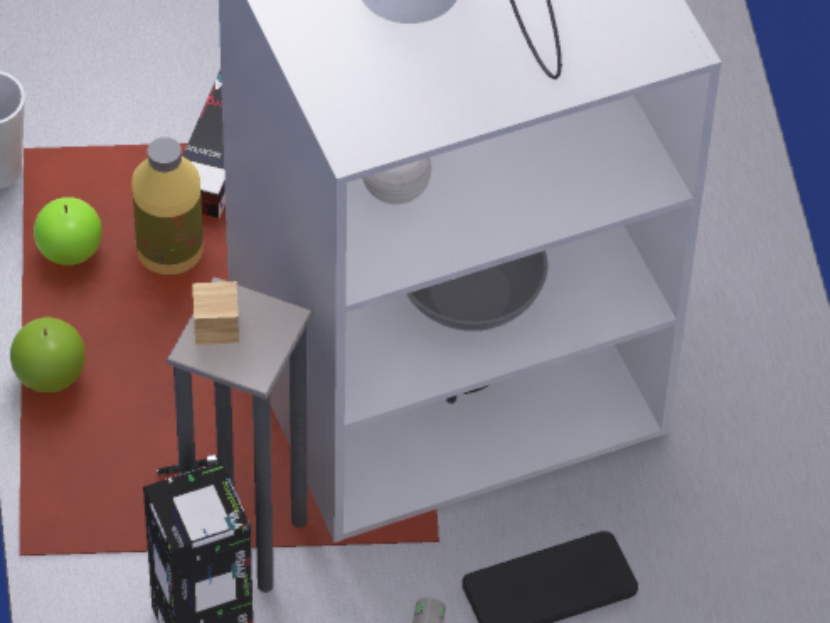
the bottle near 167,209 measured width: 6 centimetres.
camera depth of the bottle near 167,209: 317 centimetres.
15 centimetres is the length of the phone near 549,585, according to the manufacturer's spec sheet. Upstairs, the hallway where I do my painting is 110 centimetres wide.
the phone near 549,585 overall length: 15 centimetres.
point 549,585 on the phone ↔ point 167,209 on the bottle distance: 51 centimetres.
